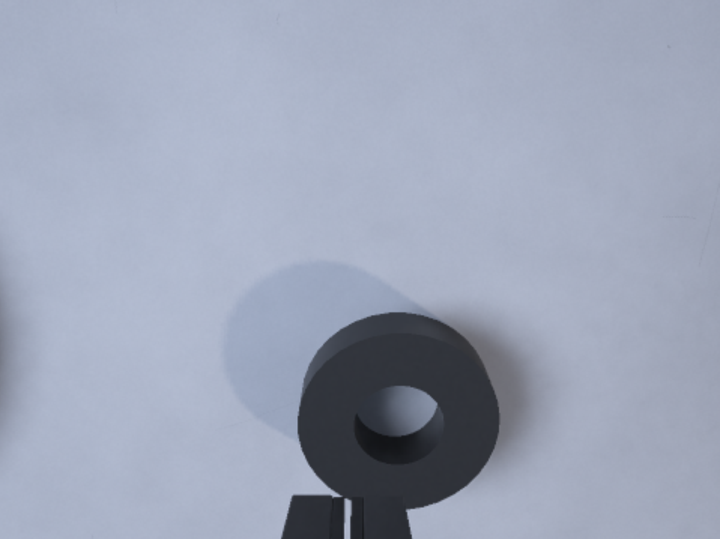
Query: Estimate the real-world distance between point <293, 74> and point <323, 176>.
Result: About 1.3 inches.
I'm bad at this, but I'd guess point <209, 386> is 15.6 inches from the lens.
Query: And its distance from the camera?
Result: About 9.9 inches.
